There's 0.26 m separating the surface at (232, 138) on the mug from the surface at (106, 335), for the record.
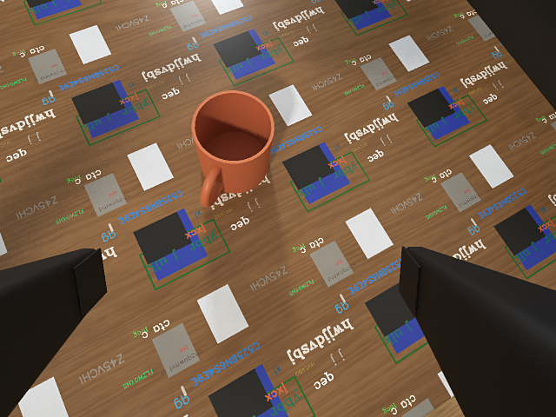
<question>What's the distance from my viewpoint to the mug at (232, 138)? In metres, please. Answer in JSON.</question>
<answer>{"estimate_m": 0.474}</answer>
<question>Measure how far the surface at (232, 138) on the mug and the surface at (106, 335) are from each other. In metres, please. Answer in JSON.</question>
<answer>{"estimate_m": 0.26}</answer>
